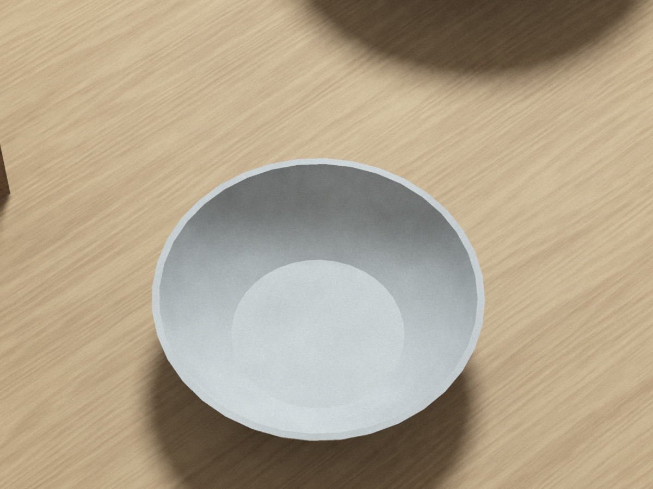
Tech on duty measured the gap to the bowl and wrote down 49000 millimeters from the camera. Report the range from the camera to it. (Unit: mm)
Roughly 870 millimeters. The 49000 millimeters figure must have the wrong number or unit.
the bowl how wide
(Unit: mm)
134 millimeters, roughly.
